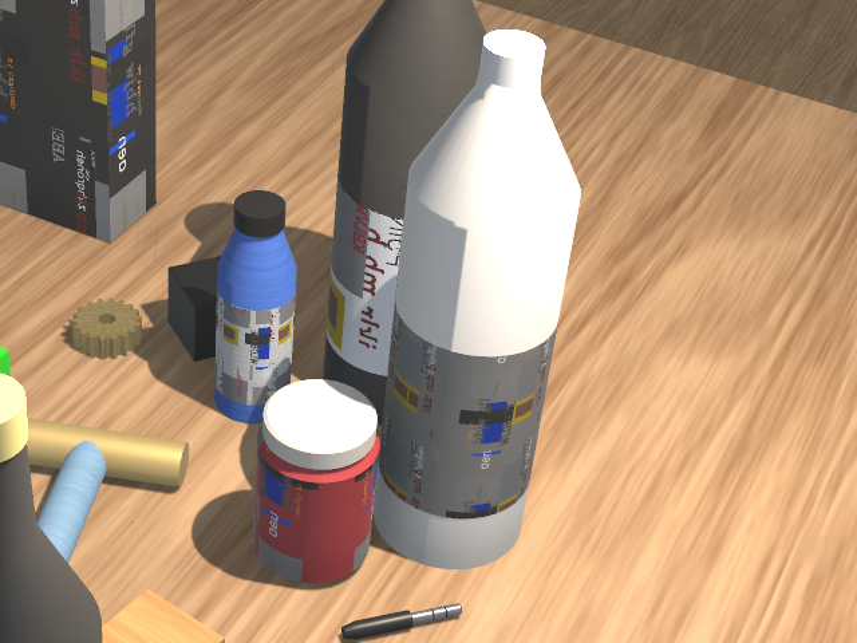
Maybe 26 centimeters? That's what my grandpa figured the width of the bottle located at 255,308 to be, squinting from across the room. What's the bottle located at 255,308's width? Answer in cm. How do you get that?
Depth: about 97.9 cm
Edges: (217, 305), (294, 307)
Size in pixels = sqrt((294 - 217)^2 + (307 - 305)^2) = 77 px
Focal length: about 1640 px
Physical size = depth * size in pixels / focal length = 97.9 * 77 / 1640 = 4.6 cm
